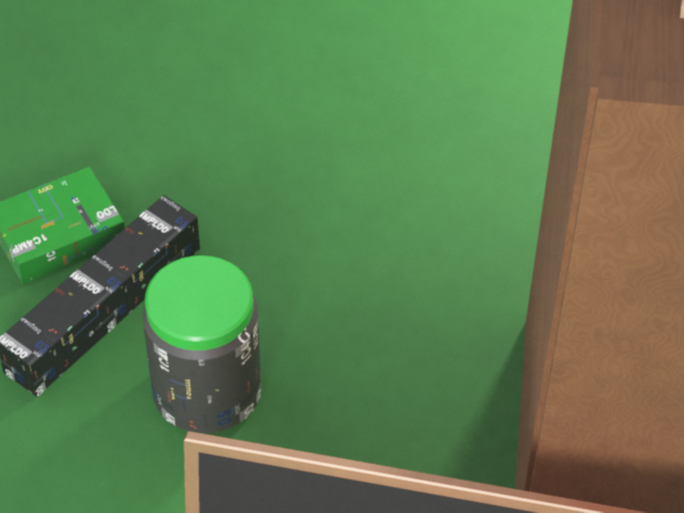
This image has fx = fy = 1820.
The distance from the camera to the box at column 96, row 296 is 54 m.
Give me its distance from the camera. I think there's been a mix-up: it looks like 54 inches, not 54 m.
